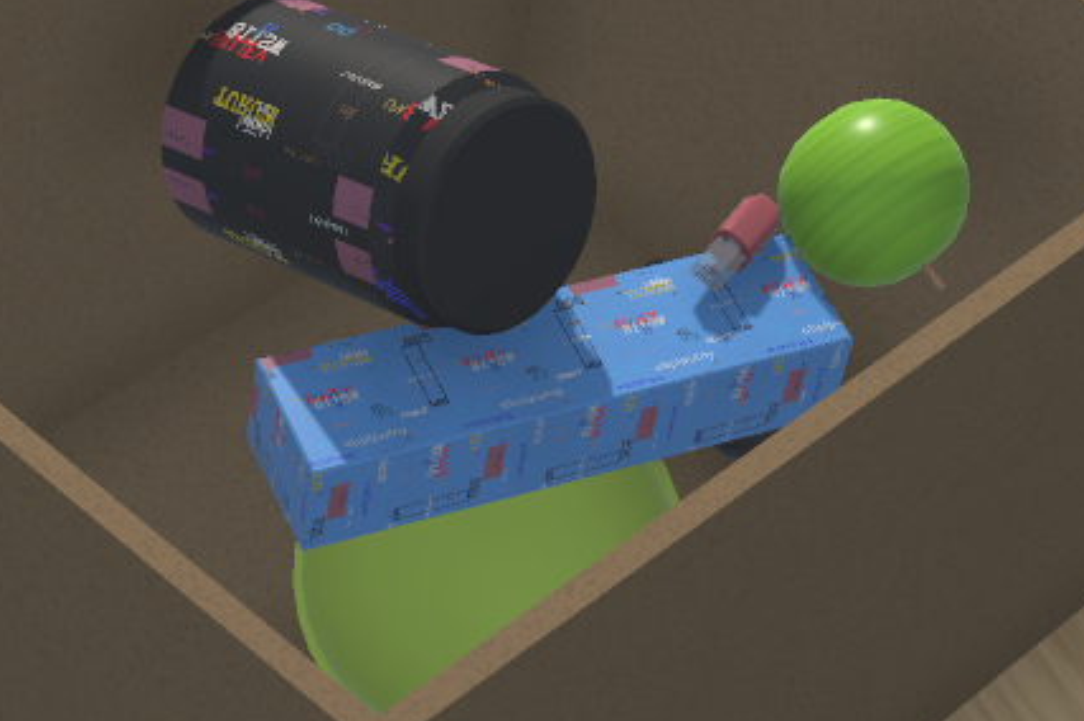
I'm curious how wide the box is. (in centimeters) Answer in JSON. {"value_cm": 5.3}
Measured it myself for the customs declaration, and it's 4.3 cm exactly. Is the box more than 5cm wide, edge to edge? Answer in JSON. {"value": false}
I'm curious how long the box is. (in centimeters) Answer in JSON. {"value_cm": 15.5}
